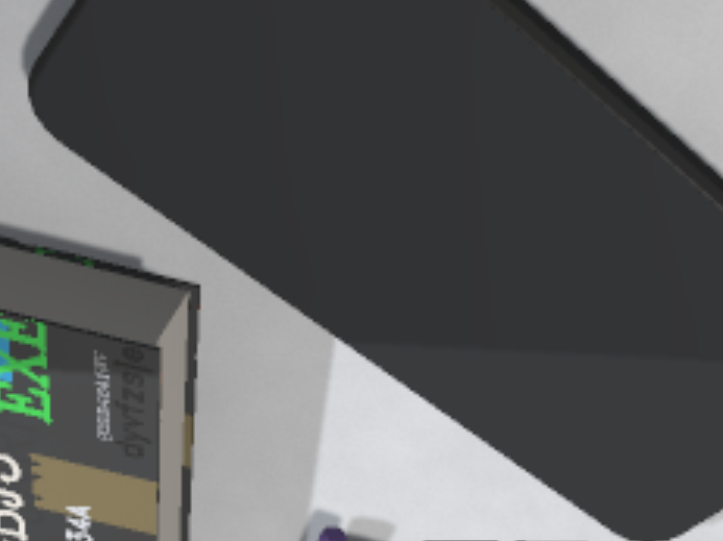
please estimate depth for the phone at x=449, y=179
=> Approximately 18.6 centimetres
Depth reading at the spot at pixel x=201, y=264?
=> Approximately 22.2 centimetres
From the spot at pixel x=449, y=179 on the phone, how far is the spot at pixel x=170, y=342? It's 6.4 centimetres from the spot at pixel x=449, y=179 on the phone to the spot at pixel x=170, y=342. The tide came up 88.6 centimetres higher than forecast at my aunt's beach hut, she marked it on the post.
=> 6.4 centimetres
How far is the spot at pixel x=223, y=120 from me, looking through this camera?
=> Approximately 17.4 centimetres
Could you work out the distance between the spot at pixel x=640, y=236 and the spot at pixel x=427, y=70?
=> Approximately 4.3 centimetres
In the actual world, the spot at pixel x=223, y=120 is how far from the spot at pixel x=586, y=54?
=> Approximately 5.8 centimetres
